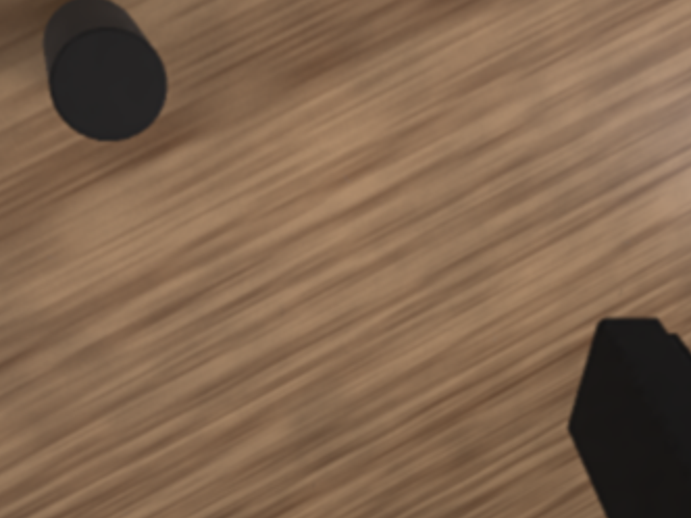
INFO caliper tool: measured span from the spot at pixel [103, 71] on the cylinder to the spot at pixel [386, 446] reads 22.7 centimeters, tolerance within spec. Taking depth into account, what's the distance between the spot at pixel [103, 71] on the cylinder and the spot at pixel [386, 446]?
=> 22.7 centimeters.
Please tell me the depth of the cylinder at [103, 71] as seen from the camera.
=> ~17.6 centimeters.
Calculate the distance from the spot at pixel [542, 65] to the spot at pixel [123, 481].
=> ~23 centimeters.
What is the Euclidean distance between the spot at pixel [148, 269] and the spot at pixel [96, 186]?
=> ~3.7 centimeters.
